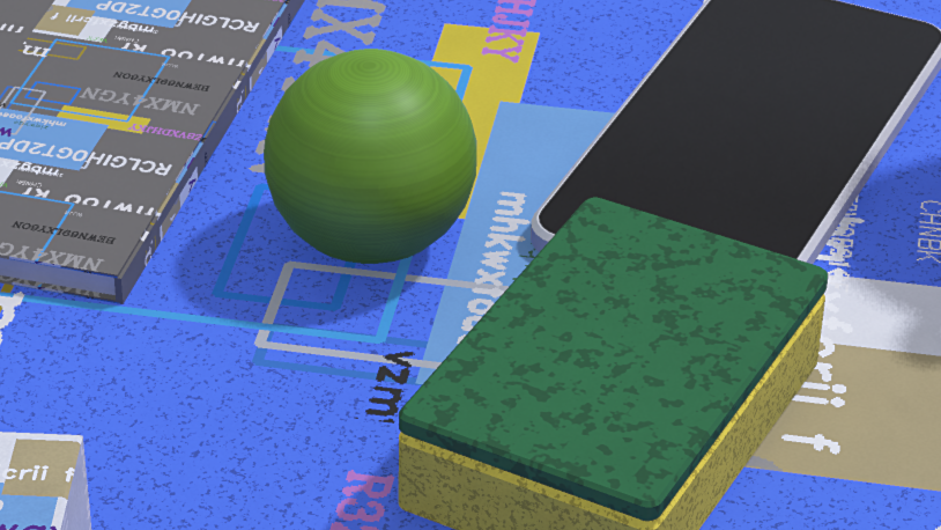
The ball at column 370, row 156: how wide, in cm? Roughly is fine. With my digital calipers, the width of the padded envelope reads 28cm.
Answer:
6cm
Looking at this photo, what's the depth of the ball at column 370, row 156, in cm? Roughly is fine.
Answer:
69cm
